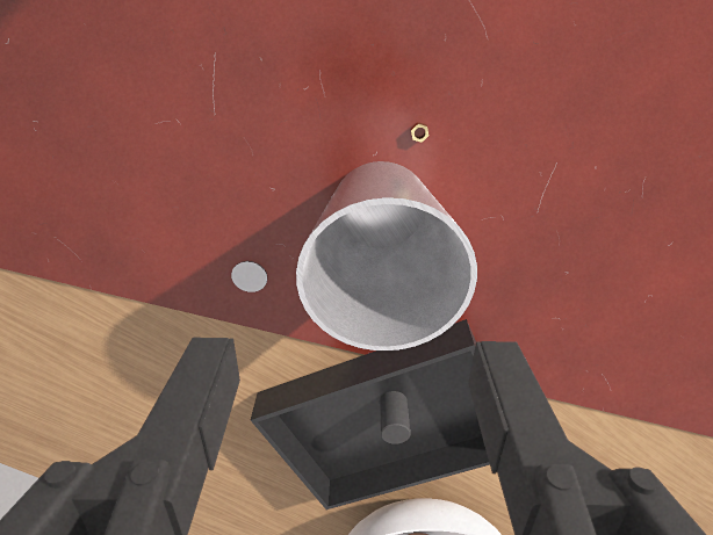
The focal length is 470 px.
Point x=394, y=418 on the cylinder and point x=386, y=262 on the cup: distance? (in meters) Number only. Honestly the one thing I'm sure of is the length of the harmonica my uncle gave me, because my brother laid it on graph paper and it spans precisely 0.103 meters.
0.133

